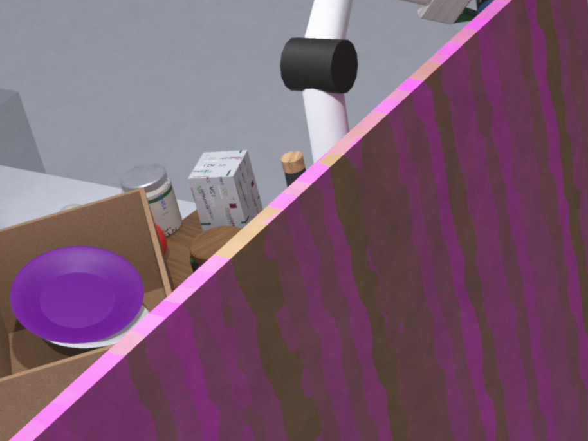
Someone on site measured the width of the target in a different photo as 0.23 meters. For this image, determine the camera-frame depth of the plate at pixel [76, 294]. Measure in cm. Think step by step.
Physical size ≈ 18.3 cm
Opposite edges: (10, 294), (143, 294)
Size in the image = 143 − 10 = 133 px
Focal length ≈ 1570 px
Distance = focal length × physical size / size in the image = 1570 × 18.3 / 133 = 216.0 cm
